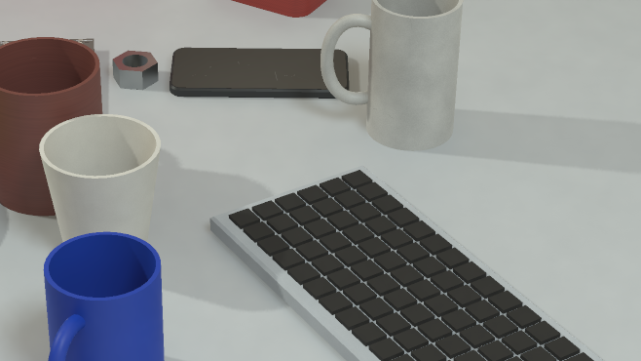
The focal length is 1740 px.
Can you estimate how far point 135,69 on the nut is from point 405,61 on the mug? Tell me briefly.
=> About 0.232 m apart.
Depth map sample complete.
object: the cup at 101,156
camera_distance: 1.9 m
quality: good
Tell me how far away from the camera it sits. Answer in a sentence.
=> That's given as 1.9 m.
